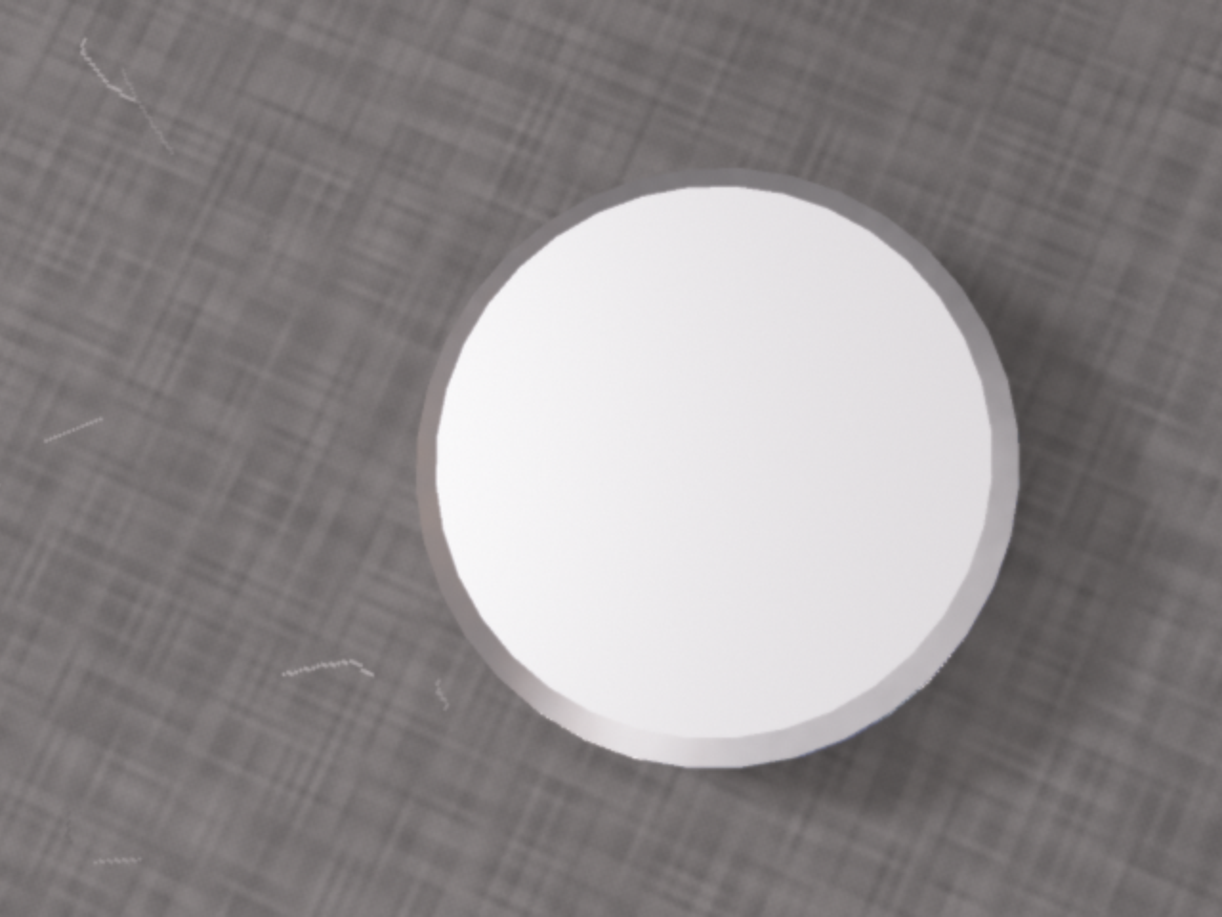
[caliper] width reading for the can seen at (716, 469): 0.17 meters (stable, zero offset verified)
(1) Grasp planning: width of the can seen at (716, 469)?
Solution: 0.17 meters wide.
